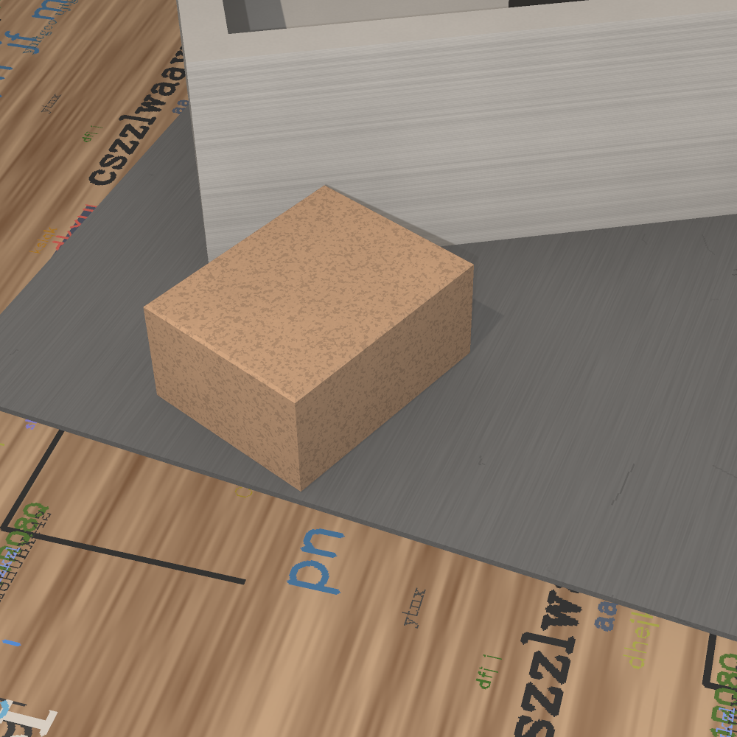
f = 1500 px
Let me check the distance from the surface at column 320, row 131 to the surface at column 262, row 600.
That's roughly 5.6 inches.
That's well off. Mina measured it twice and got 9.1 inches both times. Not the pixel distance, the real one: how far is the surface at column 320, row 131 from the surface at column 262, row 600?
I get 9.1 inches.
